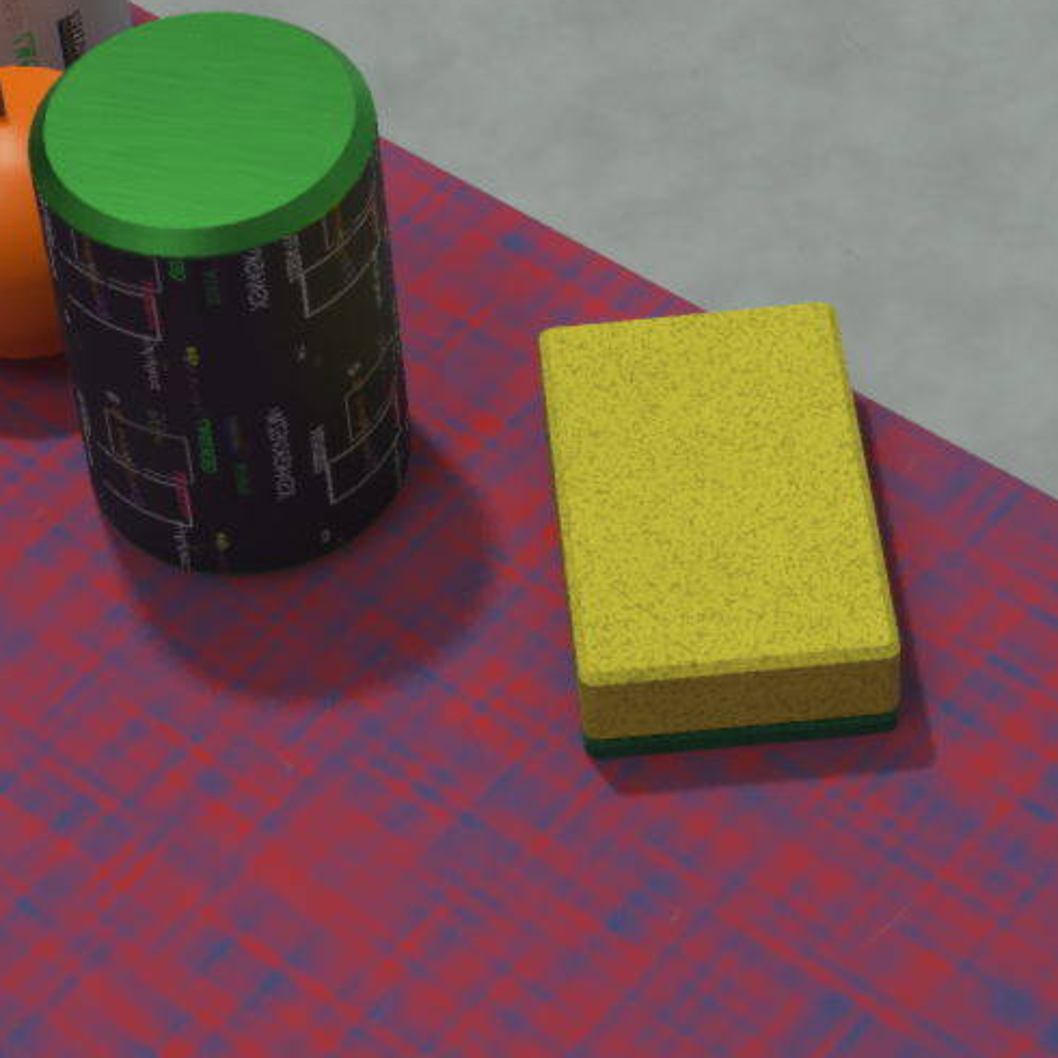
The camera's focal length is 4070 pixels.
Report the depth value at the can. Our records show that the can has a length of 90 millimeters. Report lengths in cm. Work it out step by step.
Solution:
True size = 9.0 cm, as given
Edge pixels: (182, 16), (274, 570)
Apparent size = √((274 - 182)² + (570 - 16)²) = 562 px
Distance from the camera = focal length × true size / apparent size = 4070 × 9.0 / 562 = 65.2 cm
